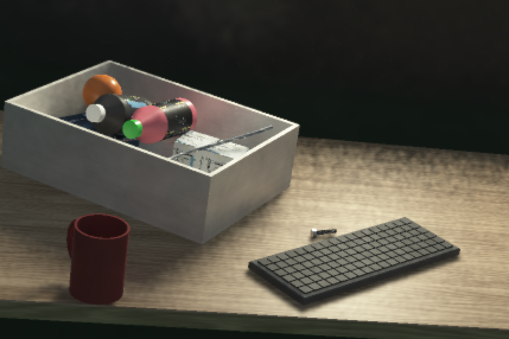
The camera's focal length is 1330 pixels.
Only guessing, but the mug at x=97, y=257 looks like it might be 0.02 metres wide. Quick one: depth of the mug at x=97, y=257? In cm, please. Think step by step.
Physical size ≈ 7.6 cm
Edges: (71, 258), (126, 258)
Size in the image = 126 - 71 = 55 px
Depth = focal length × physical size / size in the image = 1330 × 7.6 / 55 = 183.8 cm
